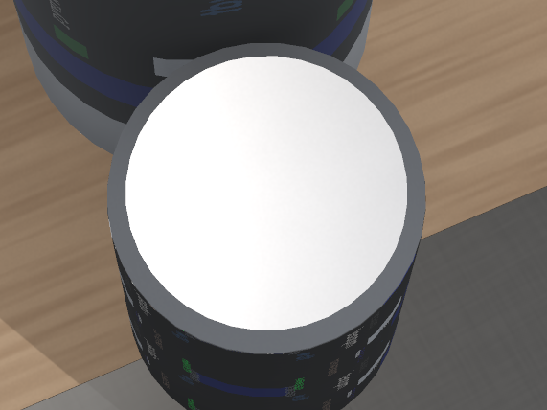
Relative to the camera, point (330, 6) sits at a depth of 24.5in.
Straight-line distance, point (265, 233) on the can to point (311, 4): 2in.
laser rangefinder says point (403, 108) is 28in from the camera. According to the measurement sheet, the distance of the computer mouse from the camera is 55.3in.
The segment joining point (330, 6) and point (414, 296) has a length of 4.5in.
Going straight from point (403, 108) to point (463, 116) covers 0.6in.
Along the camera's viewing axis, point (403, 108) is 28in out.
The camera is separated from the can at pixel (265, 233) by 22.9in.
